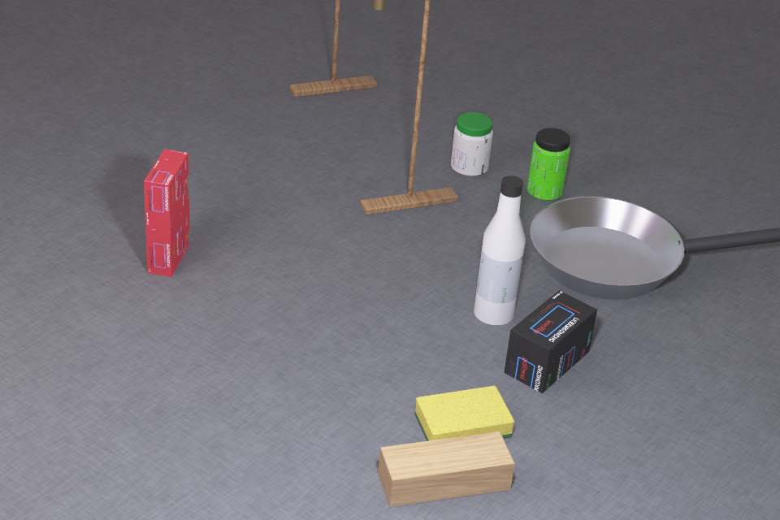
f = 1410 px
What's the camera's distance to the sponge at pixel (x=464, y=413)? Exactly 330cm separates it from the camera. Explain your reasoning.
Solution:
Depth = 330.0 cm, as given
There's nothing to calculate: the depth is 330.0 cm.
